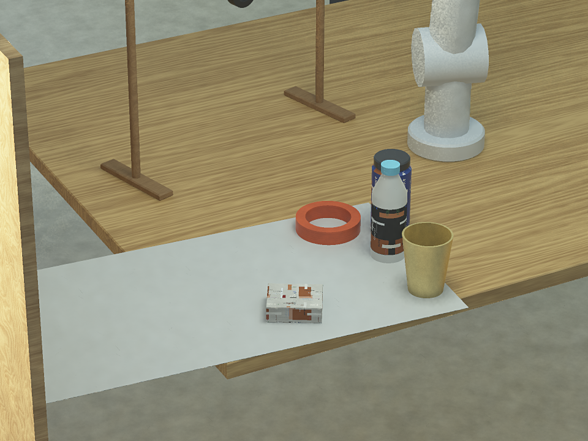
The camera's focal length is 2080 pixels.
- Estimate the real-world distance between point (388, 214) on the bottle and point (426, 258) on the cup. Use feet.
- 0.4 feet
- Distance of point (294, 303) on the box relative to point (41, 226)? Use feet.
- 6.7 feet
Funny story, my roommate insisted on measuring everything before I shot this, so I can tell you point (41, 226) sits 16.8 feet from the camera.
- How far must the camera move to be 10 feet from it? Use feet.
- 6.8 feet
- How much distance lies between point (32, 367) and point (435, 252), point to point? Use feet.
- 2.2 feet
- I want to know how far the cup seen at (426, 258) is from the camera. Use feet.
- 10.5 feet
